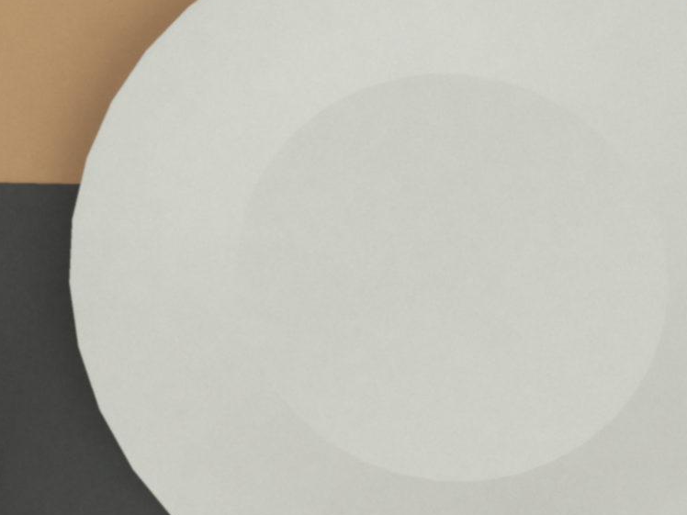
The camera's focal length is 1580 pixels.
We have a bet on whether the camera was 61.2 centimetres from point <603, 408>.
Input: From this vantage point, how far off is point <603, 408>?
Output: 54.5 centimetres.
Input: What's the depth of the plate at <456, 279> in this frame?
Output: 55.9 centimetres.
